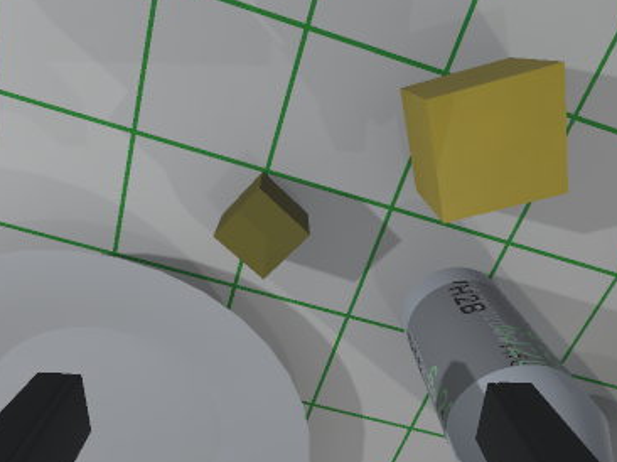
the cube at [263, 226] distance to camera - 0.2 m.
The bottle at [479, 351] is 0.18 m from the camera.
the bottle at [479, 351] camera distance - 0.18 m.
